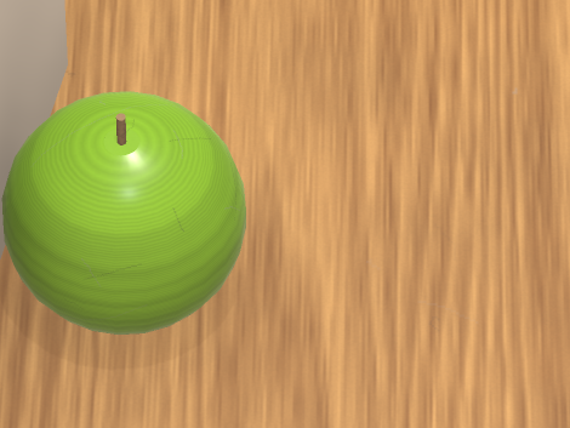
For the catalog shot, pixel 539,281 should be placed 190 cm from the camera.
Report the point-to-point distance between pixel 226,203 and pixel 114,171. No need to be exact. Around 3 cm
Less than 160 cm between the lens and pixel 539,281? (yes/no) Yes
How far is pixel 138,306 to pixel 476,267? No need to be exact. Around 10 cm
